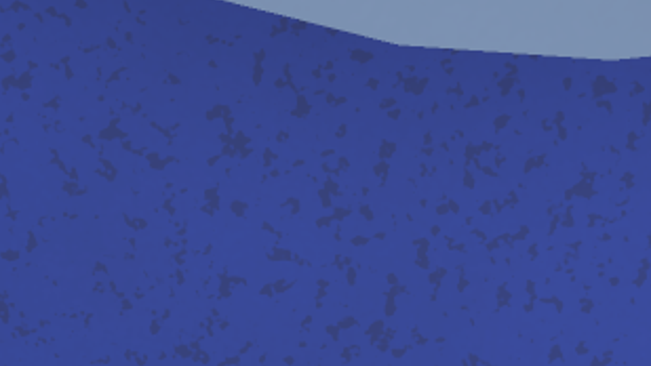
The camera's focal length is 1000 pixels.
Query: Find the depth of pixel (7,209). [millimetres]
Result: 96
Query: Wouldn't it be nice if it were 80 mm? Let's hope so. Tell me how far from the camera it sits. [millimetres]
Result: 96
